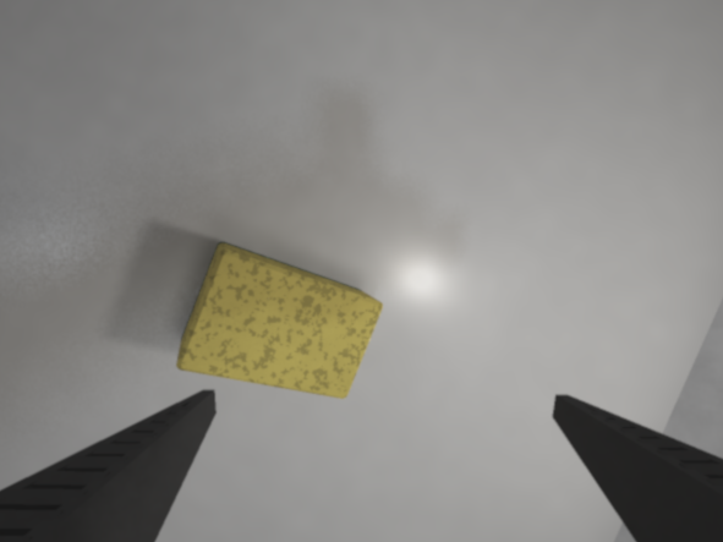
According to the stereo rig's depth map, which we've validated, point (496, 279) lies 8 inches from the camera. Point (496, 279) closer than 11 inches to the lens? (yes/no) yes
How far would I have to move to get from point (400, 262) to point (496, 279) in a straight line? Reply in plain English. 3 inches
